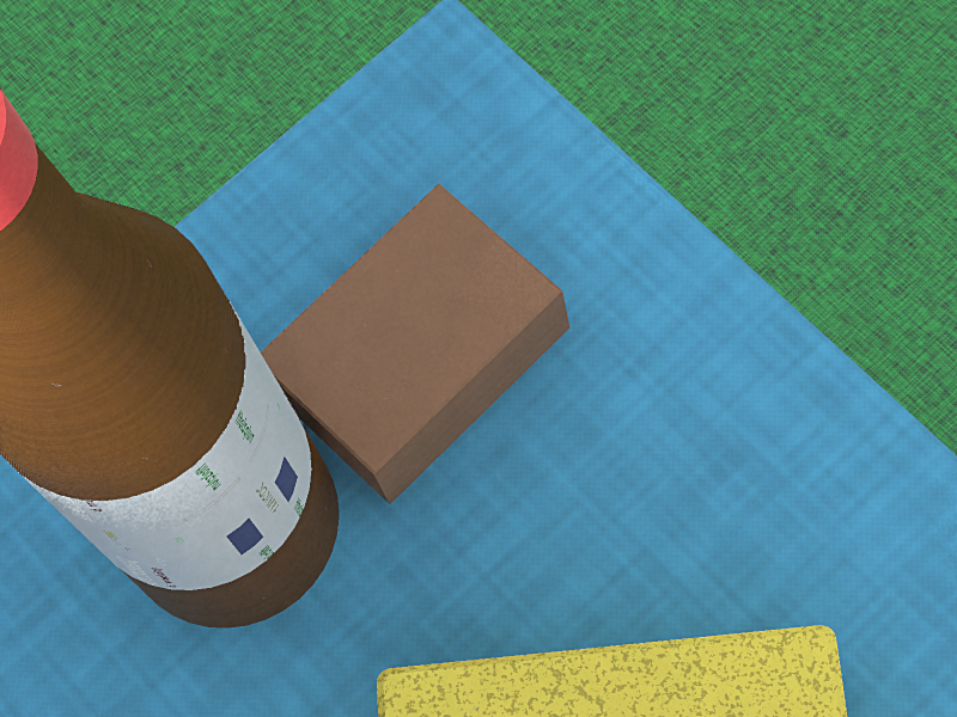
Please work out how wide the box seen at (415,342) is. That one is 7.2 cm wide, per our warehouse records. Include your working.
Actual span = 7.2 cm (your figure)
So the width is 7.2 cm.
